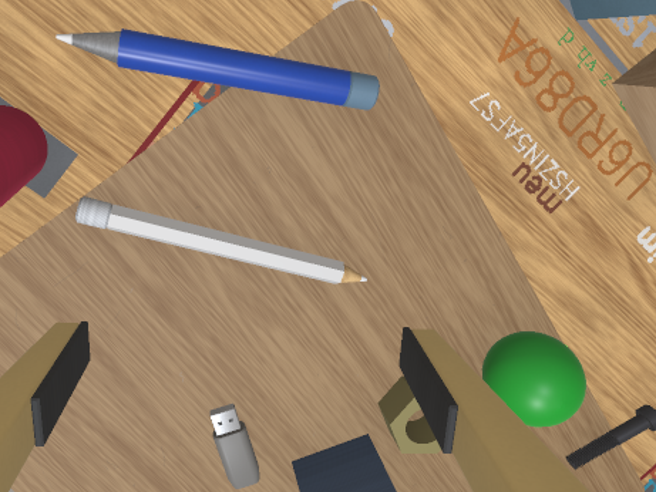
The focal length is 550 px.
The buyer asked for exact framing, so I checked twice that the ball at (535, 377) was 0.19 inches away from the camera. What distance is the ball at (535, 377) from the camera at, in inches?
About 10 inches, going by the photo. Is 0.19 inches a typo?
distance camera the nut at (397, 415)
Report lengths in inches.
About 10.5 inches
